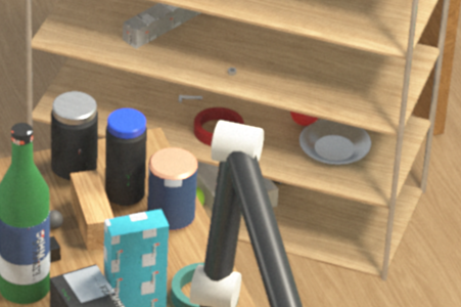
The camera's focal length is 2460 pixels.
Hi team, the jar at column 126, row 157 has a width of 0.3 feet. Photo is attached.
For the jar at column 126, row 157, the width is 0.3 feet.
